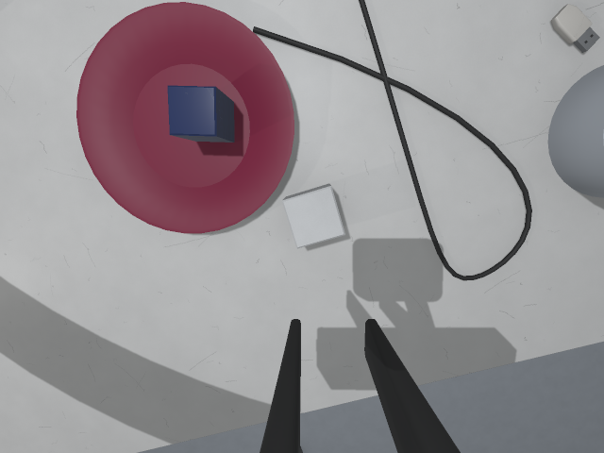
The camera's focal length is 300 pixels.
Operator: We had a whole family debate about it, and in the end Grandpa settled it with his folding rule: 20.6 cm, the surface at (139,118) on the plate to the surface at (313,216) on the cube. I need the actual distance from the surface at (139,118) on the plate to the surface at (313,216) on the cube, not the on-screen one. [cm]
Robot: 20.6
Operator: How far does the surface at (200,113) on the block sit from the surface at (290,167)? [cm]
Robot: 10.3
